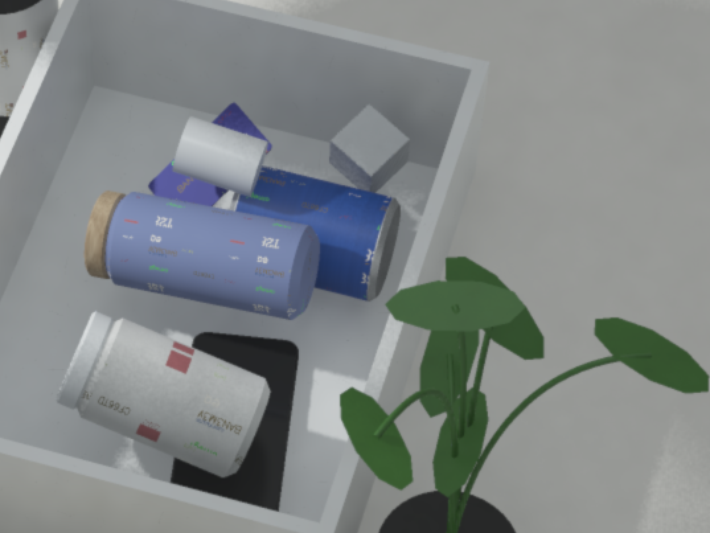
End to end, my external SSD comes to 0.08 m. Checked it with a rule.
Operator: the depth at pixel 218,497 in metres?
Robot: Roughly 1.67 m from the viewpoint.
